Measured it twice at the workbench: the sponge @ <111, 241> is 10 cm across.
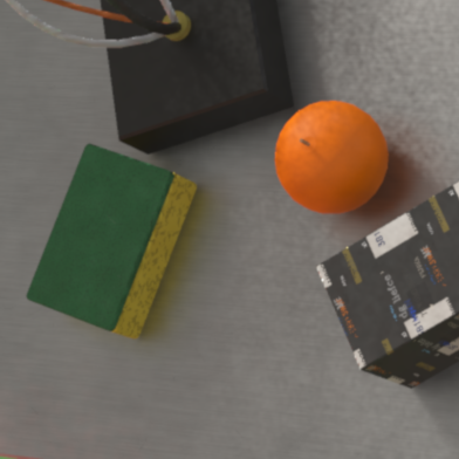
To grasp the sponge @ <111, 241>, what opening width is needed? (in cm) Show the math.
Physical span = 10.0 cm (given)
There's nothing to calculate: the width is 10.0 cm.
